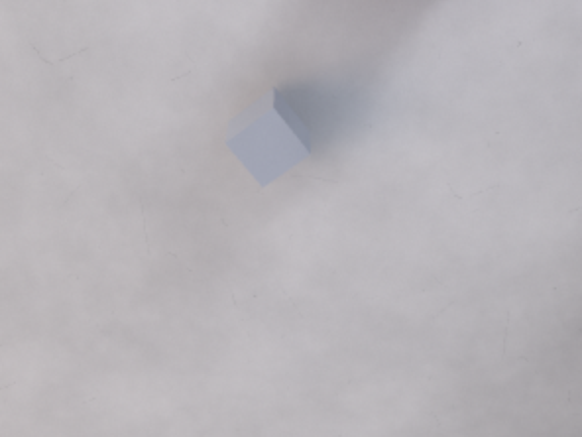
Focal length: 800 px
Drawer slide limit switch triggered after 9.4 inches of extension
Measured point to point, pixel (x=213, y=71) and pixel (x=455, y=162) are 5.3 inches apart.
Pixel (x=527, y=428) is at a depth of 20.3 inches.
